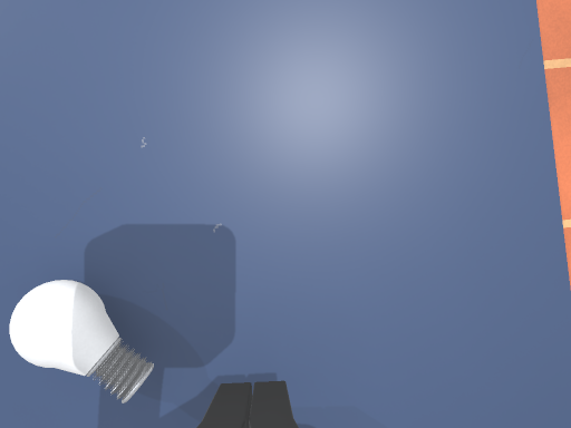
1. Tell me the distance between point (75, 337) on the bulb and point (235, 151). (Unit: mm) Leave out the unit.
71
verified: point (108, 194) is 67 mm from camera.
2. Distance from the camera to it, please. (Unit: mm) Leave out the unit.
67
